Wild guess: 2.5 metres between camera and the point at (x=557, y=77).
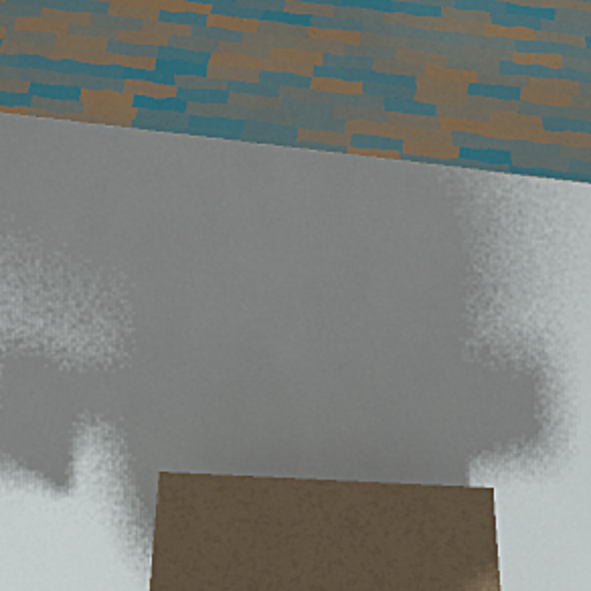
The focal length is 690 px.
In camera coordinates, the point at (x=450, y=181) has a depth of 0.261 metres.
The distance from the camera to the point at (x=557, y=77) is 1.541 metres.
